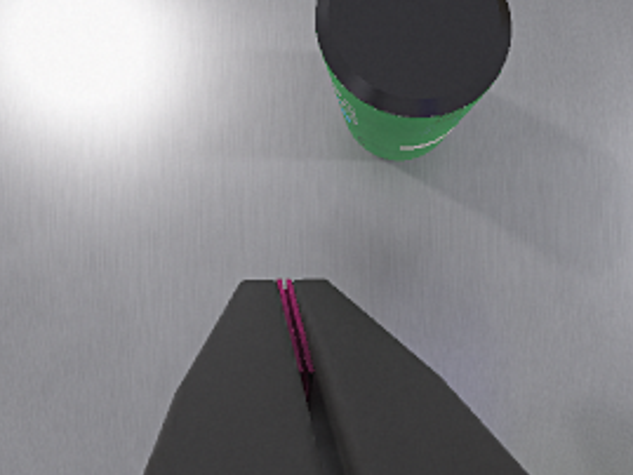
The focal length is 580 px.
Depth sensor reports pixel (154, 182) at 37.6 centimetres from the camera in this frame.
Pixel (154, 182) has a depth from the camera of 37.6 centimetres.
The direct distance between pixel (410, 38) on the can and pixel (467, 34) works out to 1.9 centimetres.
